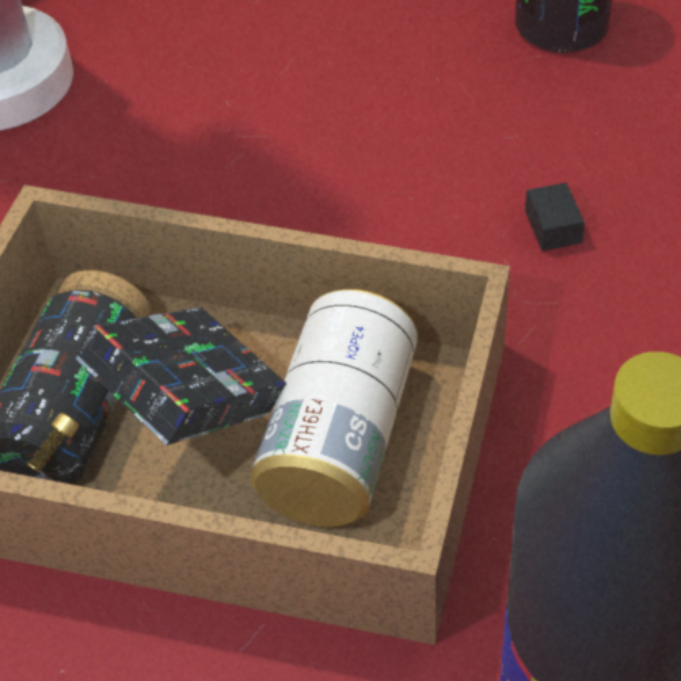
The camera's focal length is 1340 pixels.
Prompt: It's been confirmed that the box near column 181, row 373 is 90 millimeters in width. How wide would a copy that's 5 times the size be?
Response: 450 millimeters

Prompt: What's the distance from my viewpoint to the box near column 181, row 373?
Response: roughly 773 millimeters

